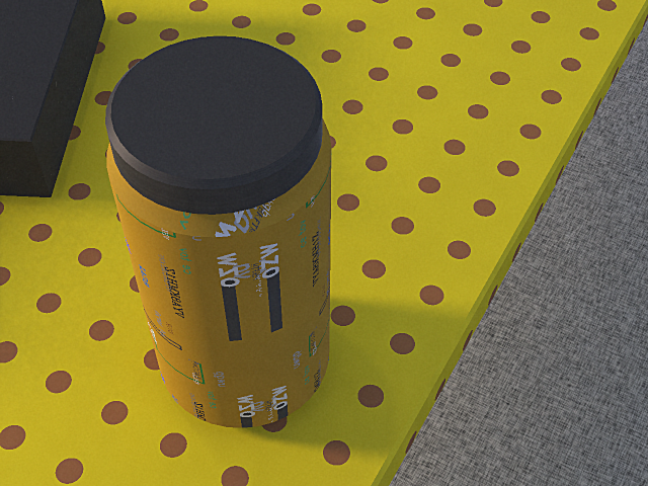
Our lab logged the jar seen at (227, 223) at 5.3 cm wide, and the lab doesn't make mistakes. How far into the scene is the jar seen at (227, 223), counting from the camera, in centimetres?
The distance between the lens and the jar seen at (227, 223) is 22.1 cm.
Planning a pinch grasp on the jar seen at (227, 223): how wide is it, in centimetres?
The width of the jar seen at (227, 223) is 5.3 cm.
